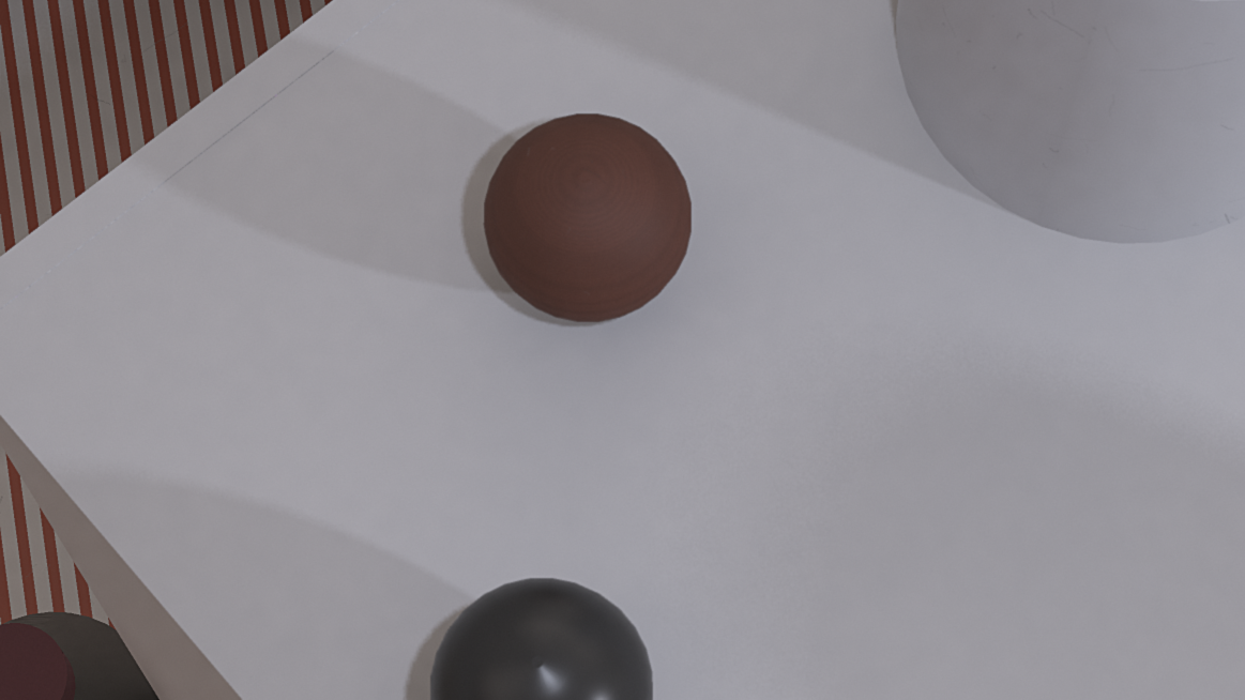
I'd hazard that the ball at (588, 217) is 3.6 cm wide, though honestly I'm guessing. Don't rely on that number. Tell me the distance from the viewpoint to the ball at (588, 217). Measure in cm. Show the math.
Real span ≈ 3.9 cm
Edges: (484, 217), (691, 217)
Span in pixels = 691 - 484 = 207 px
Focal length ≈ 3350 px
Depth = focal length · real span / span in pixels = 3350 · 3.9 / 207 = 63.1 cm
